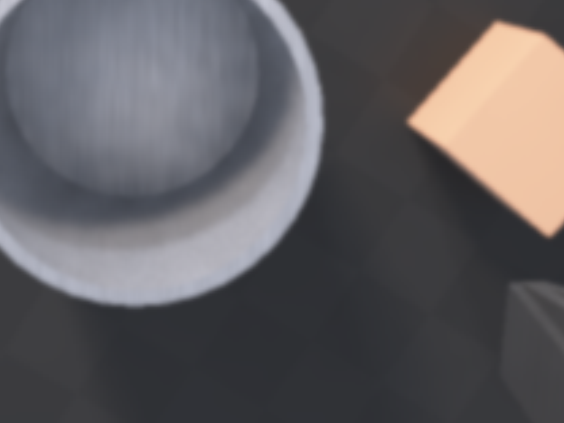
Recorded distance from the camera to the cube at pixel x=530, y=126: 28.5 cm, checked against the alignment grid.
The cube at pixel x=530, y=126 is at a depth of 28.5 cm.
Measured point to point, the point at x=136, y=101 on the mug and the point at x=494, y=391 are 13.3 cm apart.
